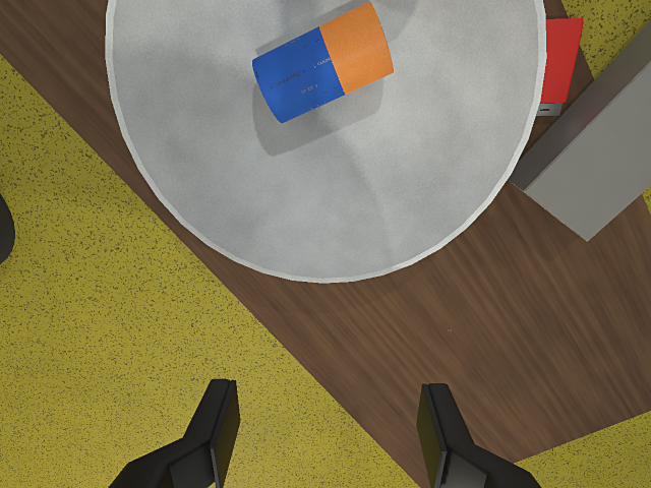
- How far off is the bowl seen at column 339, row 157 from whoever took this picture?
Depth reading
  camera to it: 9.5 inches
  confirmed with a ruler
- 9.5 inches
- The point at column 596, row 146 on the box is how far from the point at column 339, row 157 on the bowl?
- 5.5 inches
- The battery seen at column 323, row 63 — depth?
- 7.3 inches
